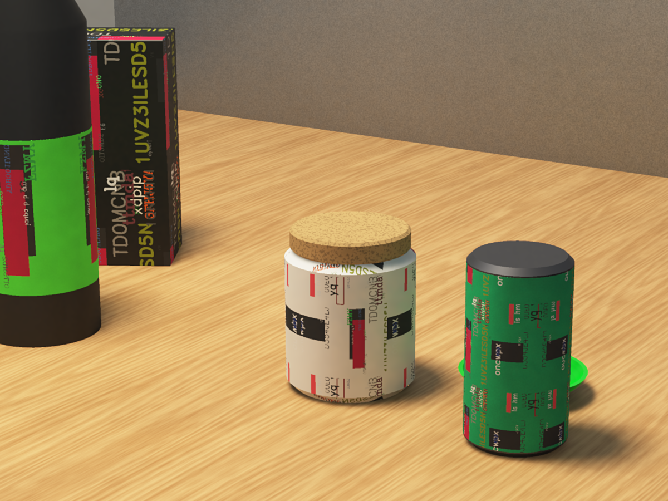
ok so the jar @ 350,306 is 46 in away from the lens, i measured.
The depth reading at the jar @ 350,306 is 46 in.
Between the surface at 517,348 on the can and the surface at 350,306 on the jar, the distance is 5.8 in.
